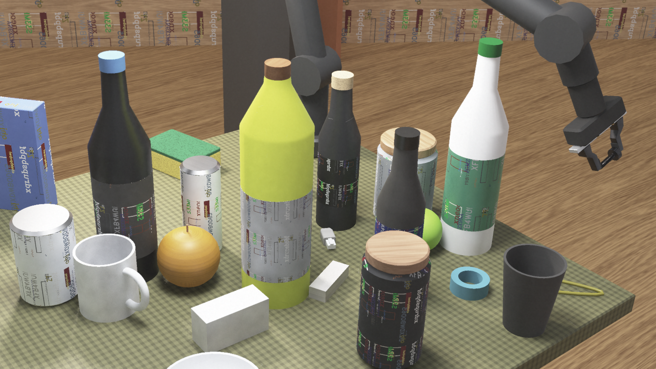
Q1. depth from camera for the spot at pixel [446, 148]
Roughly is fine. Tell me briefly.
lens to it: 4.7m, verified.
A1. The camera is 4.7m from the spot at pixel [446, 148].

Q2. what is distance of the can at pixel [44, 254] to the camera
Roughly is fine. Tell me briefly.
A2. Depth: 1.4m.

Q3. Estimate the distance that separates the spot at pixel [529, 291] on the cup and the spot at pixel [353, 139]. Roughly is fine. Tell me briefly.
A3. I get 0.45m.

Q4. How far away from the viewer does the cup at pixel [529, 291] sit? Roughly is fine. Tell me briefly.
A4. That's 1.37m.

